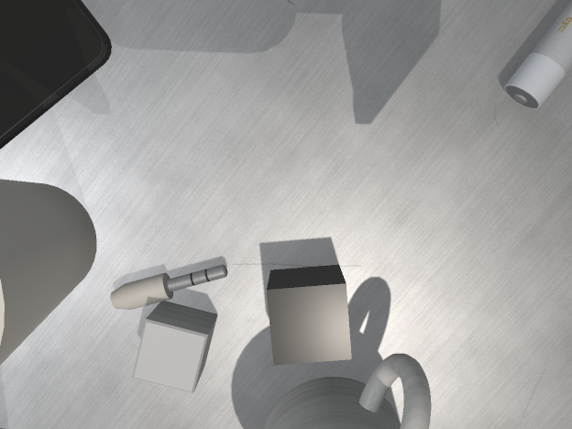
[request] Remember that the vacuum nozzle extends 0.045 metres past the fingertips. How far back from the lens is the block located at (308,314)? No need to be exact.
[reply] approx. 0.21 metres
